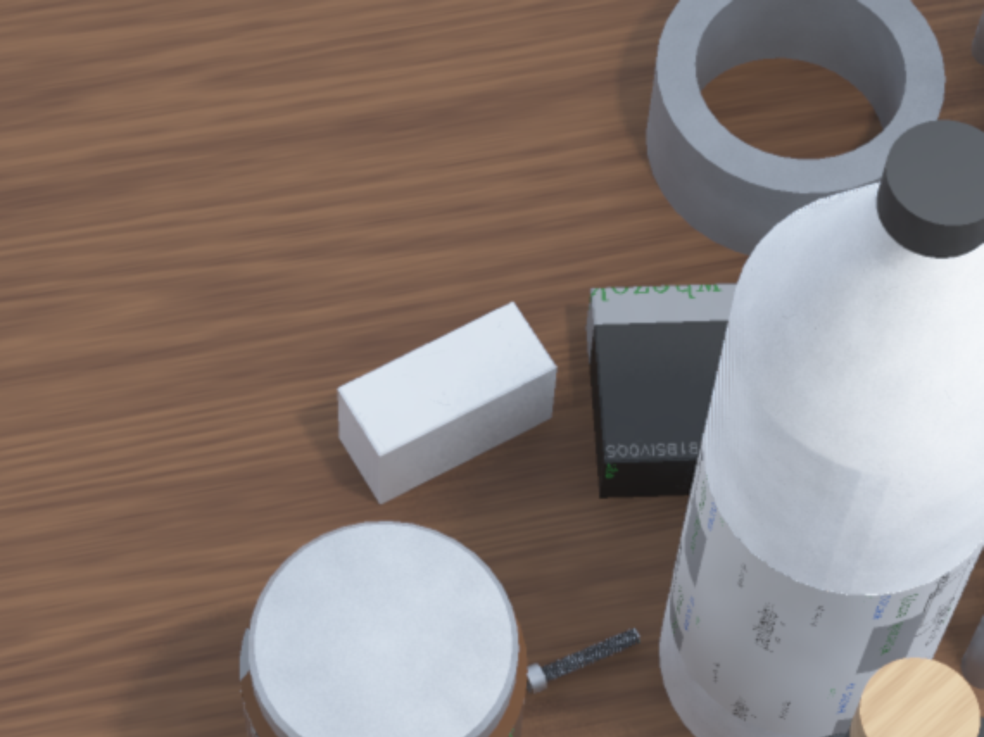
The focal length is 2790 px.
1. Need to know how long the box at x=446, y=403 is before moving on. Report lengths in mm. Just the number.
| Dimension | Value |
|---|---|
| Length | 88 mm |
88
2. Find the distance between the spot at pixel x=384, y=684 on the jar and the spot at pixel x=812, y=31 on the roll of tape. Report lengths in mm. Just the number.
391
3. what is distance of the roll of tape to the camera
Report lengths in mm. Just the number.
1189
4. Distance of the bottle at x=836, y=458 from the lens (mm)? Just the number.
826
